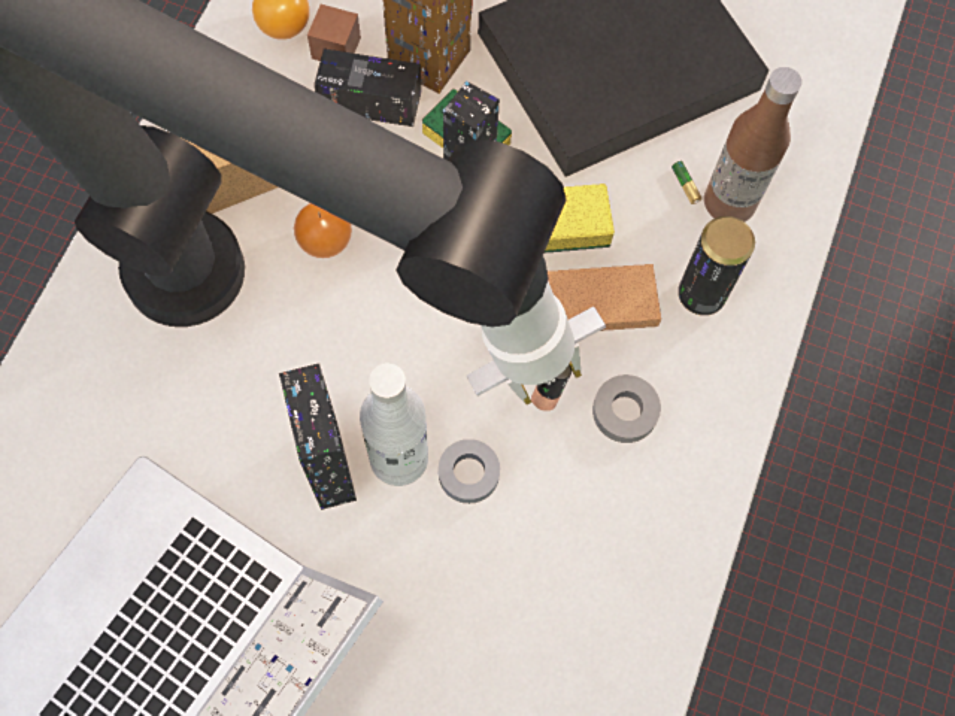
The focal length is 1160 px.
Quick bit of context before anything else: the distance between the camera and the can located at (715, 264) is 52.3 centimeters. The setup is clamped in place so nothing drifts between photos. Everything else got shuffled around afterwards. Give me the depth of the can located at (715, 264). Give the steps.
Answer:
Depth = 52.3 cm, as given
No estimate is needed, so the answer is 52.3 cm.
